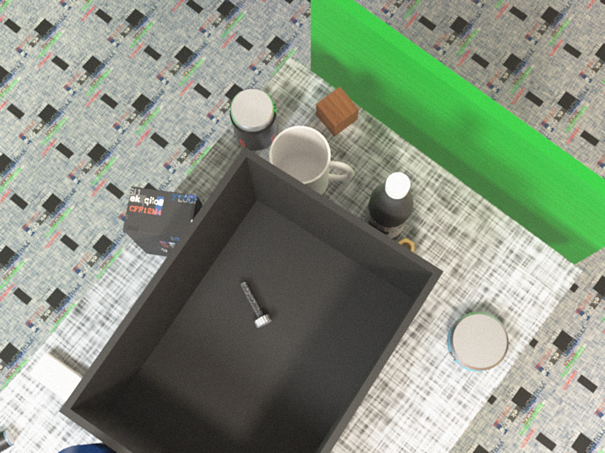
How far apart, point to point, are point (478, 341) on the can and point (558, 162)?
279 millimeters
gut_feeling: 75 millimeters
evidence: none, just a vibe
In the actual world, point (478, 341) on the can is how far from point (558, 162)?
279 millimeters
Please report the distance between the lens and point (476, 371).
1223 millimeters
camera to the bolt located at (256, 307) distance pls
1244 millimeters
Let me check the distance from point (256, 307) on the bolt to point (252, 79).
1226 millimeters
